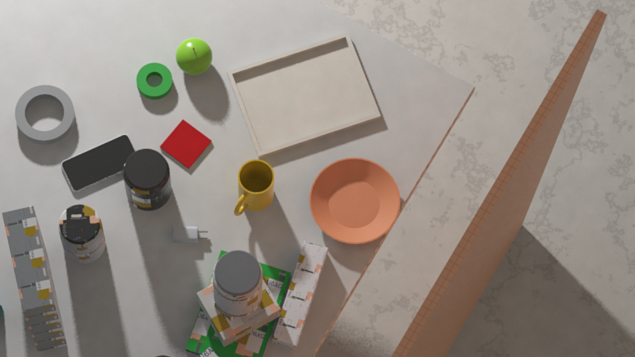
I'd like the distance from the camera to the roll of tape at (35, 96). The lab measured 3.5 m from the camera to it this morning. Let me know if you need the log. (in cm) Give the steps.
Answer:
Distance from the camera = 350.0 cm (as stated)
So the depth is 350.0 cm.
